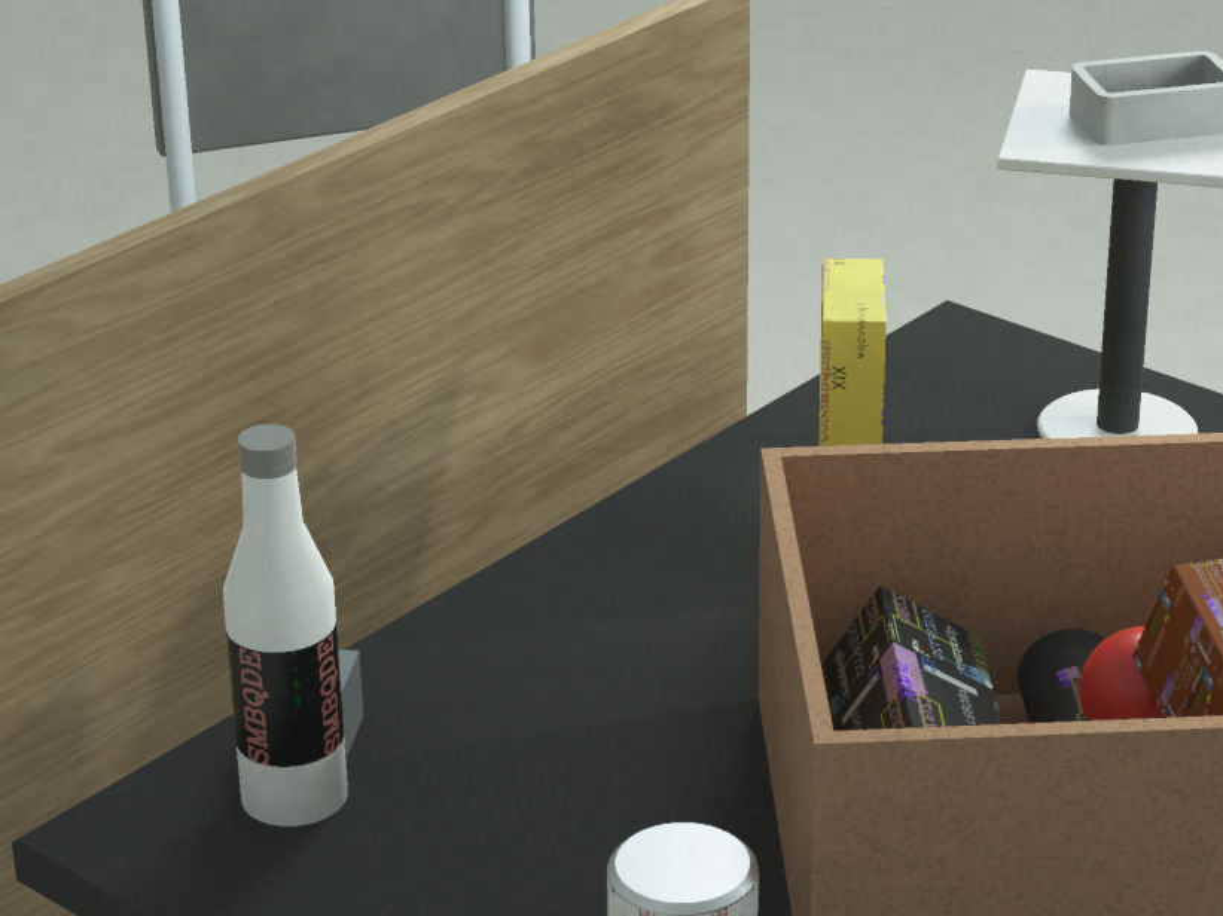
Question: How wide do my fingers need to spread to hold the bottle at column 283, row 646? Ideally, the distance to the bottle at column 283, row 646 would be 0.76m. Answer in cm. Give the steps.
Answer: Distance ≈ 167.5 cm
Edges: (227, 629), (335, 621)
Size in pixels = √((335 − 227)² + (629 − 621)²) = 108 px
Focal length ≈ 3080 px
Real size = distance × size in pixels ÷ focal length = 167.5 × 108 ÷ 3080 = 5.9 cm
